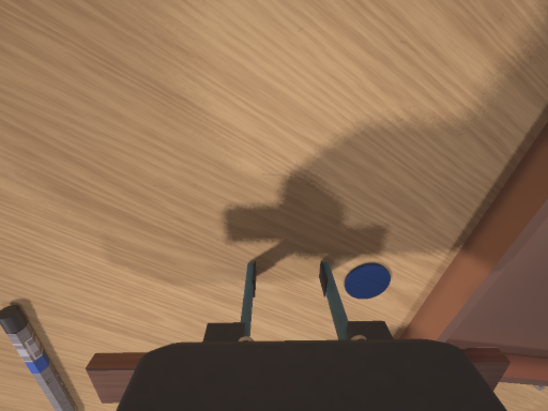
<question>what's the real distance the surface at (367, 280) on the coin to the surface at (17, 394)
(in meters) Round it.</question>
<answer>~0.25 m.</answer>
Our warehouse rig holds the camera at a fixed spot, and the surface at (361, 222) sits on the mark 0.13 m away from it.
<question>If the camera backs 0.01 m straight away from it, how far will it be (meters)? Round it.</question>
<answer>0.14 m.</answer>
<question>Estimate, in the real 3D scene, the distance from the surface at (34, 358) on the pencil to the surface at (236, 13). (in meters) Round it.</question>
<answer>~0.21 m.</answer>
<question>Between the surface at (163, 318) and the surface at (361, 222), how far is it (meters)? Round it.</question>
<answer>~0.13 m.</answer>
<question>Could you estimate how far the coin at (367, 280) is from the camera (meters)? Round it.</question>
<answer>~0.15 m.</answer>
